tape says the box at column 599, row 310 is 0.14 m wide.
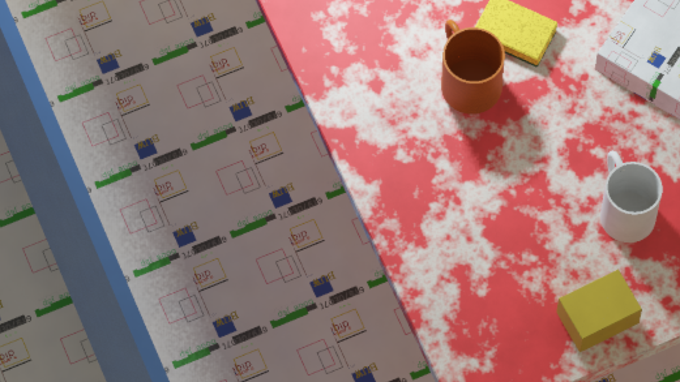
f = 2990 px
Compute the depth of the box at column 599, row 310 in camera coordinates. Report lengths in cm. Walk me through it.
True size ≈ 14.0 cm (from the question)
Endpoints: (565, 327), (632, 294)
Apparent size = √((632 − 565)² + (327 − 294)²) = 75 px
Distance from the camera = focal length × true size ÷ apparent size = 2990 × 14.0 ÷ 75 = 558.1 cm
